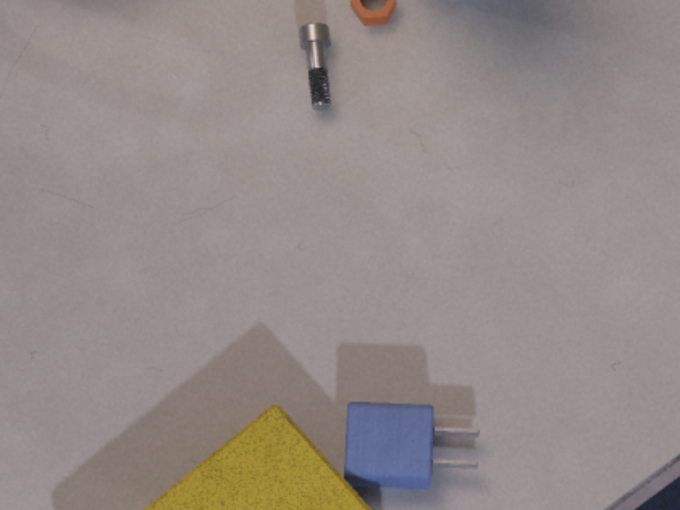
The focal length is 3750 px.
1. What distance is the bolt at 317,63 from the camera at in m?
Measured from the camera, the bolt at 317,63 is 1.48 m away.
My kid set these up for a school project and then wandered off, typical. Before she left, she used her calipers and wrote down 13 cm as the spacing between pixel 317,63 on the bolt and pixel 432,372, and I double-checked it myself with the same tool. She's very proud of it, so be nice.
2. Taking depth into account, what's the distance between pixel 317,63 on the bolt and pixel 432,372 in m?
A straight line from pixel 317,63 on the bolt to pixel 432,372 would be 0.13 m long.
